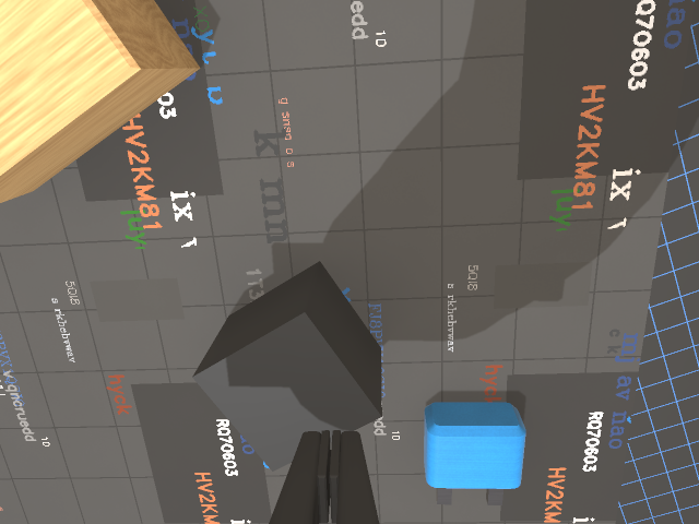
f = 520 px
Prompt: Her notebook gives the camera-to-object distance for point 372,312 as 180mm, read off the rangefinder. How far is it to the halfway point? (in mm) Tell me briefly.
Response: It works out to 90 mm.

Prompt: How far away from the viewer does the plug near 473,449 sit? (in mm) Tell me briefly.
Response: The camera is separated from the plug near 473,449 by 176 mm.

